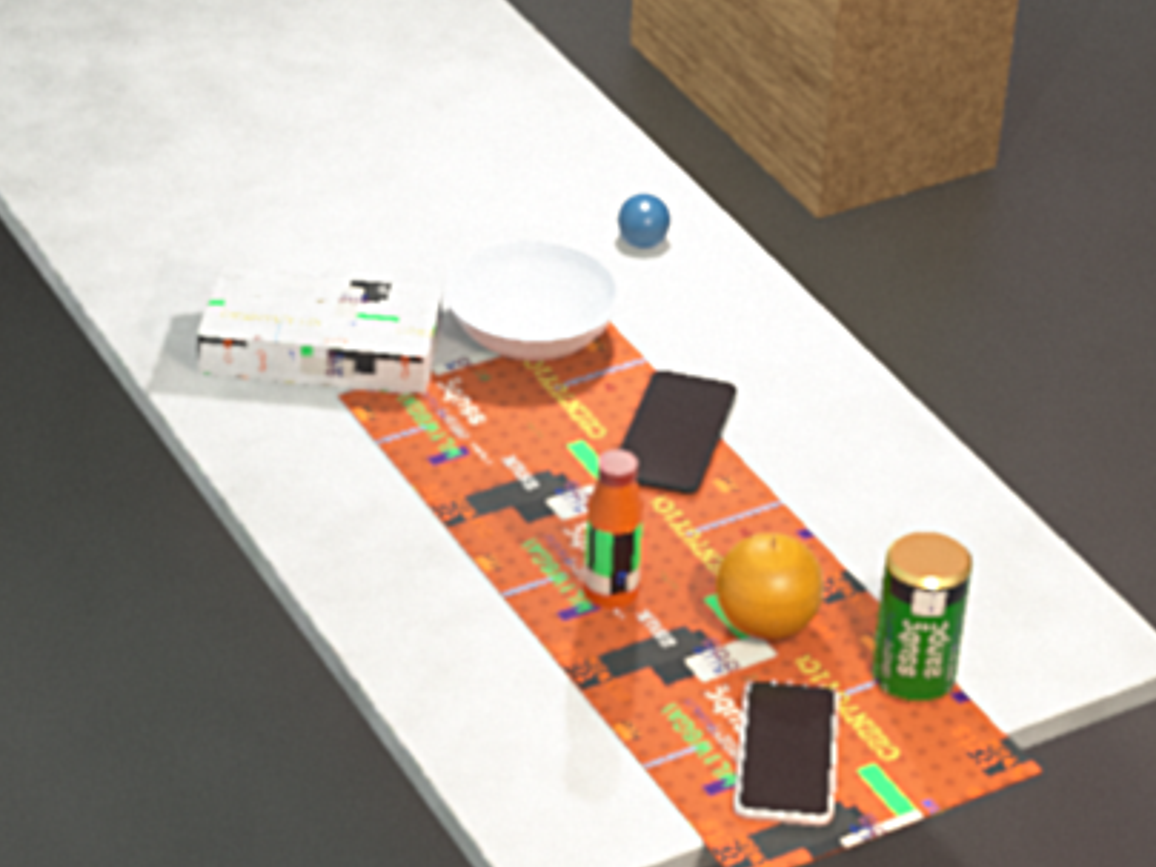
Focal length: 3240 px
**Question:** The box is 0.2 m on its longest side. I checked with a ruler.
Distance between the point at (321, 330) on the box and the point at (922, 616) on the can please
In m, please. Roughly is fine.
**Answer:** Around 0.6 m

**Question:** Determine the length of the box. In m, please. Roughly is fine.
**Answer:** 0.2 m

